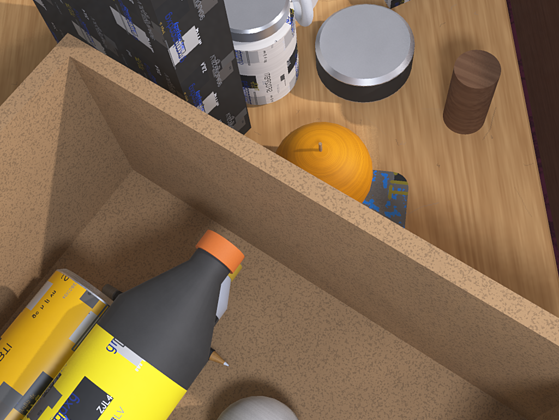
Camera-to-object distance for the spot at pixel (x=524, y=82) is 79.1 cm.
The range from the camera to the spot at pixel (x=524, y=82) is 79.1 cm.
